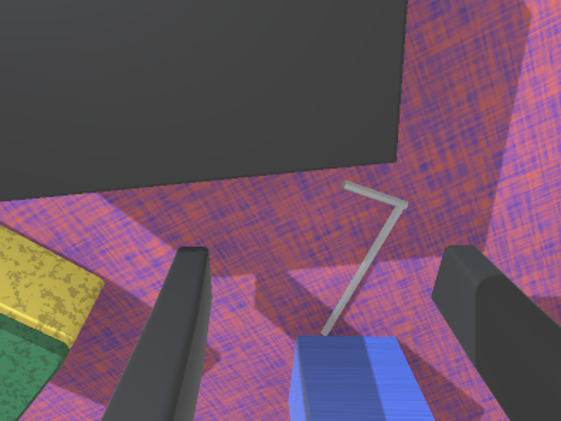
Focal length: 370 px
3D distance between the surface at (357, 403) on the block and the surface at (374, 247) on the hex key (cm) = 5
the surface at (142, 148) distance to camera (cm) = 6
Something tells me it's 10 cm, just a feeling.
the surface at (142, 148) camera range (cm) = 6
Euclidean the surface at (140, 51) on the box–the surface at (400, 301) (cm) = 13
